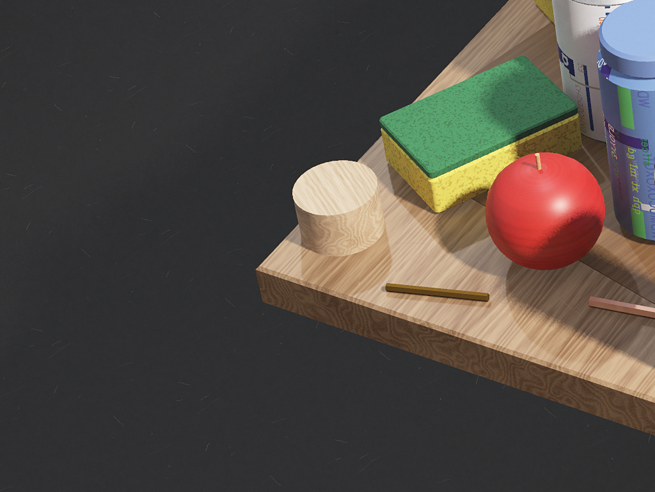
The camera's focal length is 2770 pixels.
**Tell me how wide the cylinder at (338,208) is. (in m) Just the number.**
0.05

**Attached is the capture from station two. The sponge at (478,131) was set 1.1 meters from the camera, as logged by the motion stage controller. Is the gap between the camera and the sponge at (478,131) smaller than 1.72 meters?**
Yes.

